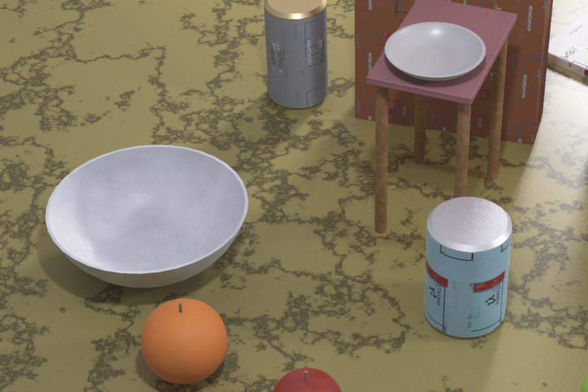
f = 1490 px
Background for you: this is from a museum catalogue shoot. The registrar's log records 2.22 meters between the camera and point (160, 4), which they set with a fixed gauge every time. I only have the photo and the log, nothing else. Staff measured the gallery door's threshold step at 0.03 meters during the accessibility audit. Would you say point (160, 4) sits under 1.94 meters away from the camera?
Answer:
no
